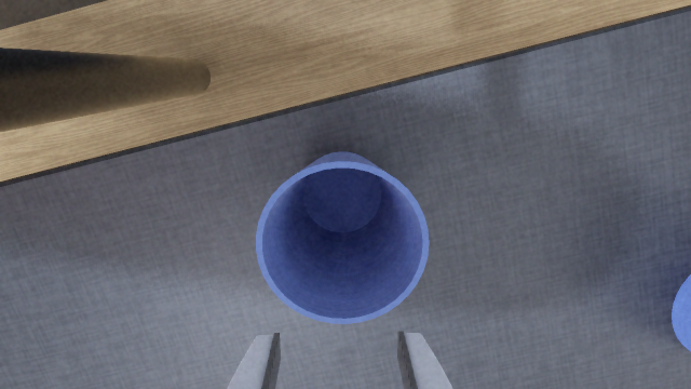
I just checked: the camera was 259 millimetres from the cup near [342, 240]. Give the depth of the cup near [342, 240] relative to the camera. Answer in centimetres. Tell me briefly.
You said it's 25.9 cm.

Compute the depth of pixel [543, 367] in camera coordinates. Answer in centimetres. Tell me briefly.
The depth is 29.6 cm.

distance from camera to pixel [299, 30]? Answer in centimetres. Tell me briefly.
99.2 cm from the camera.

